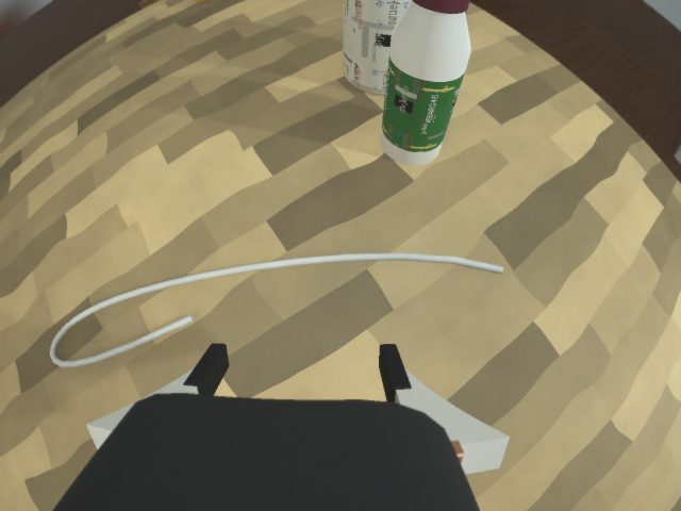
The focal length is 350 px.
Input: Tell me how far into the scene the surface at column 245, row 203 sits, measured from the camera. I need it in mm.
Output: 226
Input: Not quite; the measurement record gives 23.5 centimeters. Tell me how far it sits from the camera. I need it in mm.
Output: 235
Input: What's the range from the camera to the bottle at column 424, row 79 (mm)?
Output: 172
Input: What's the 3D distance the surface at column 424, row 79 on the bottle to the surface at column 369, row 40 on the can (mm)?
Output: 83
